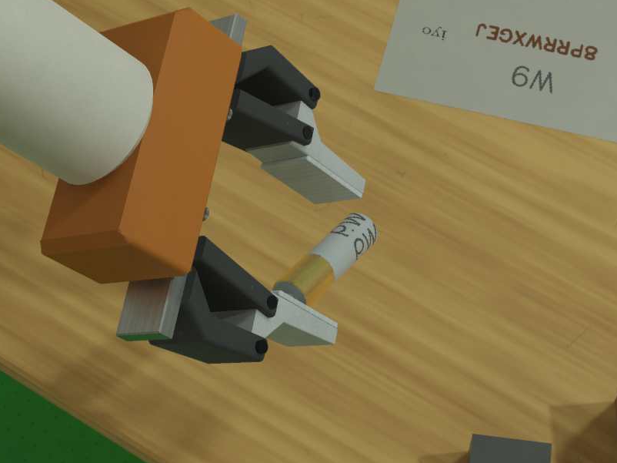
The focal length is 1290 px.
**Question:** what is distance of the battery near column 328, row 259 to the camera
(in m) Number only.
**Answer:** 0.453

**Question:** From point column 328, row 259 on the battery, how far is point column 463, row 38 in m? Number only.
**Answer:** 0.2

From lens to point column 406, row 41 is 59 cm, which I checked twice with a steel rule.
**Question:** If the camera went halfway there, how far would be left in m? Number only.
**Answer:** 0.295

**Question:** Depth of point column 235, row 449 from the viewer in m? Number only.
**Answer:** 0.518

